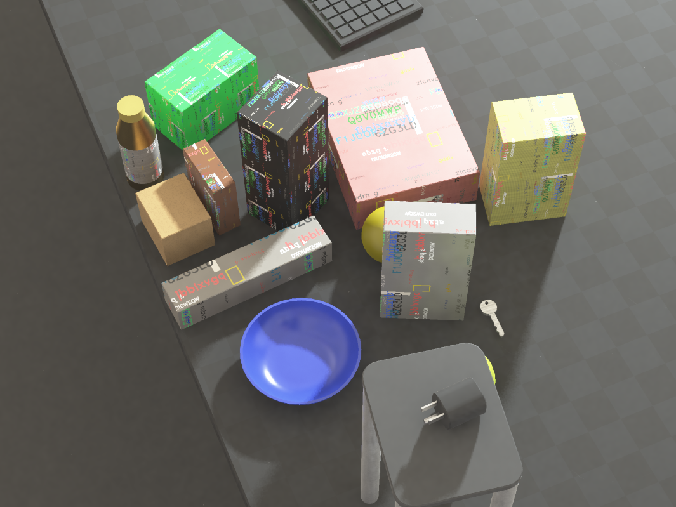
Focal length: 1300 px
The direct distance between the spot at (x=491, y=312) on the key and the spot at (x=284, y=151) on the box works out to 12 in.
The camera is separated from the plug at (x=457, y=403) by 43 in.
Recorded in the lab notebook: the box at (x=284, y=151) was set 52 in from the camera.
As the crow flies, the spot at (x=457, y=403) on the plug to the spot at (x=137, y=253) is 48 in.
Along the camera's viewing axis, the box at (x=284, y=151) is 52 in out.
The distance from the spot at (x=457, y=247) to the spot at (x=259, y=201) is 10 in.
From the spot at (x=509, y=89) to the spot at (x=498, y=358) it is 15 in.
